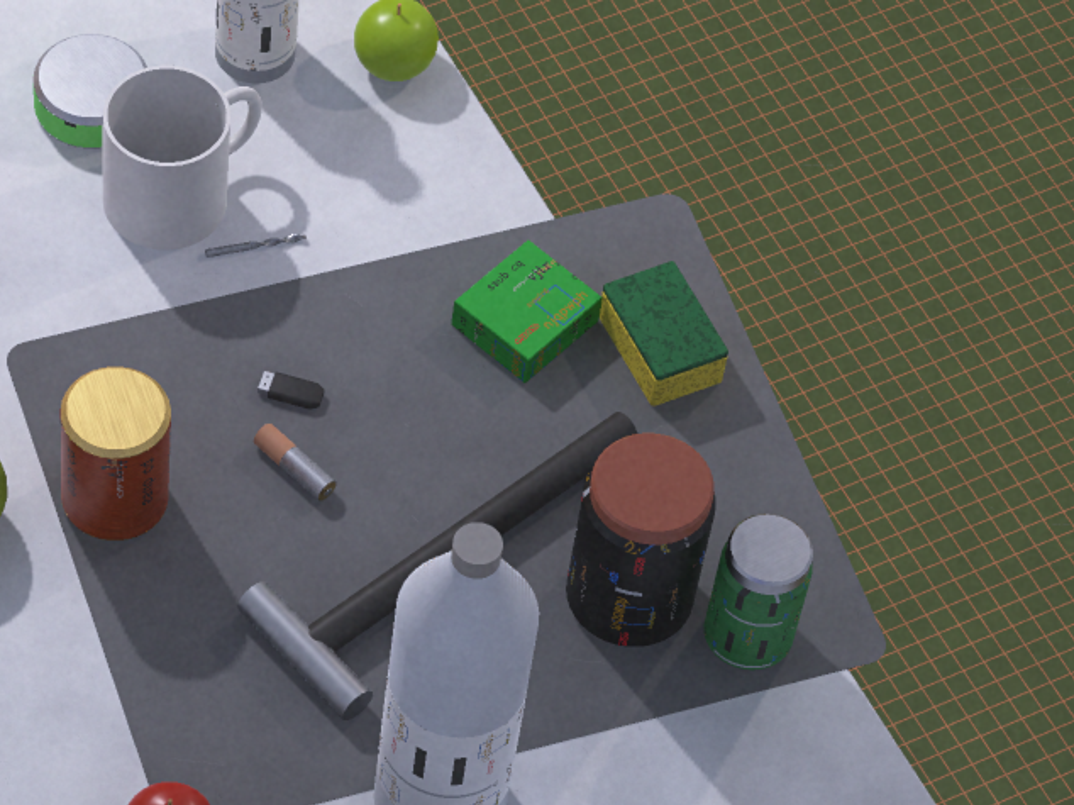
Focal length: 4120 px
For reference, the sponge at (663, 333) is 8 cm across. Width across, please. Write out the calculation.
Physical size ~ 8.0 cm (from the question)
No estimate is needed, so the answer is 8.0 cm.
